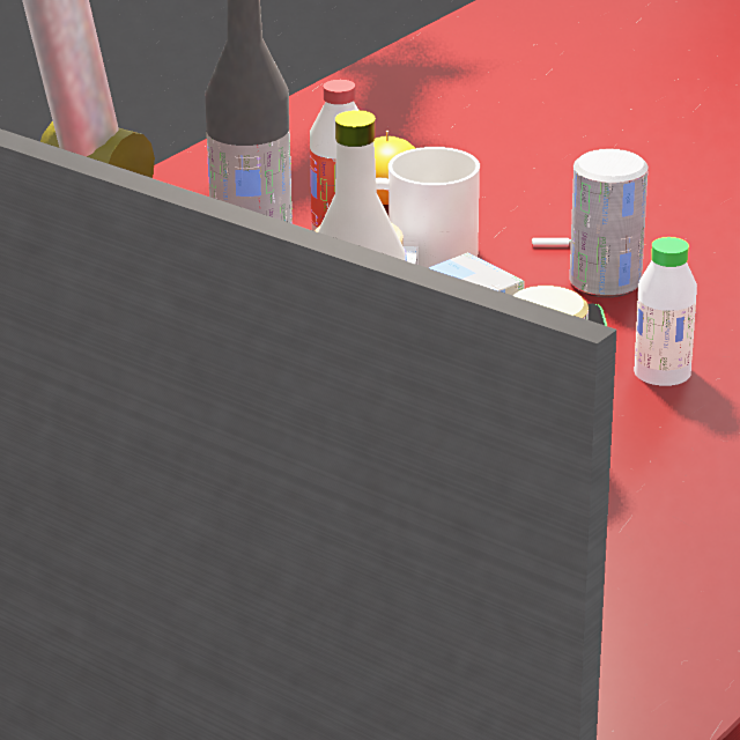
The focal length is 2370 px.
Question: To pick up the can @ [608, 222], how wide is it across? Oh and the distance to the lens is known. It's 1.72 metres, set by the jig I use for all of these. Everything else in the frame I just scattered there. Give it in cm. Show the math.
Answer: Distance from the camera ~ 172.0 cm (as stated)
Edge pixels: (571, 221), (644, 224)
Apparent span = sqrt((644 - 571)**2 + (224 - 221)**2) = 73 px
Real span = distance from the camera * apparent span / focal length = 172.0 * 73 / 2370 = 5.3 cm
